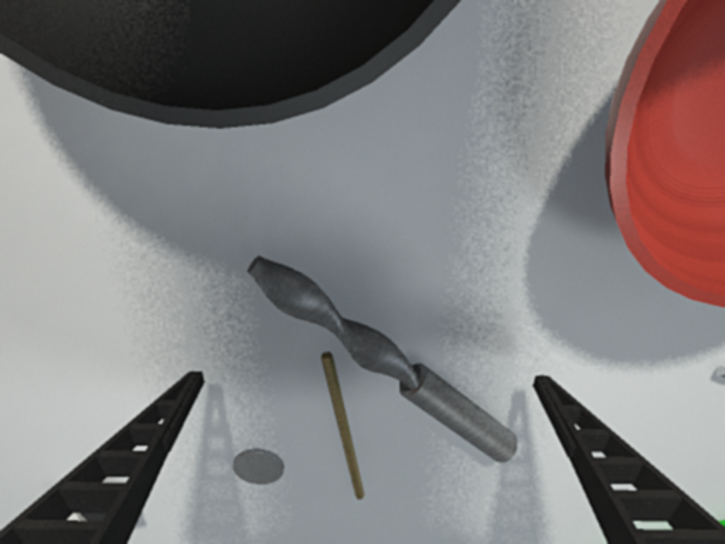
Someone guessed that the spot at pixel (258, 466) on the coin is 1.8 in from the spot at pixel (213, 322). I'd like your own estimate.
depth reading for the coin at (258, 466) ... 6.5 in
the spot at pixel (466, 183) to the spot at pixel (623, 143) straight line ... 1.6 in
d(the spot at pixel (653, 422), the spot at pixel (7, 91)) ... 9.2 in
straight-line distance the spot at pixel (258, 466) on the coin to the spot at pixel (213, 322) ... 2.8 in
